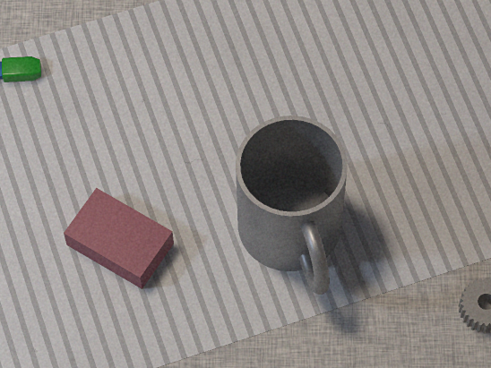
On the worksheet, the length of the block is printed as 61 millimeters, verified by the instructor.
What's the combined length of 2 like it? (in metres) 0.122 m
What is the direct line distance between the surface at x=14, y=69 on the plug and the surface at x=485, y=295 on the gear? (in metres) 0.343 m
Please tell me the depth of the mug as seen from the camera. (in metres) 1.129 m
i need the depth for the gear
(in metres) 1.09 m
